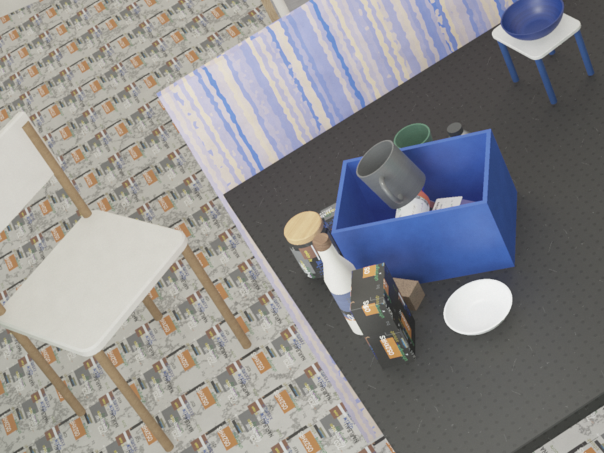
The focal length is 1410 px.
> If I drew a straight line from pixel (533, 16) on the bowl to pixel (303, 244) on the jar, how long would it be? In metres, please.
It's about 0.68 m.
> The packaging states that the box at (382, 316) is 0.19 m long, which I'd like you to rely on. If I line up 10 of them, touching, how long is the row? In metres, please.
That would be 1.9 m.
